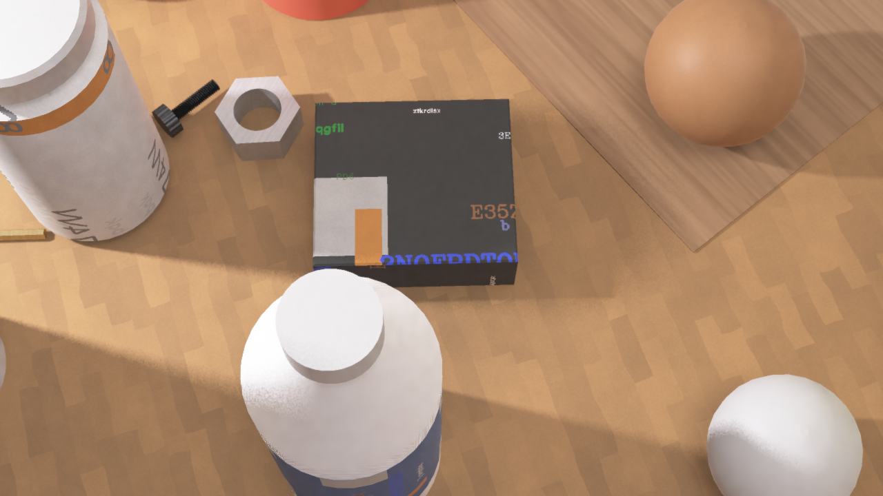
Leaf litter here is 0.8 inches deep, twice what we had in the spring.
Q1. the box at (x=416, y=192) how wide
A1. ~3.2 inches

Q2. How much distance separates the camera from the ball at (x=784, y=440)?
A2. ~17 inches

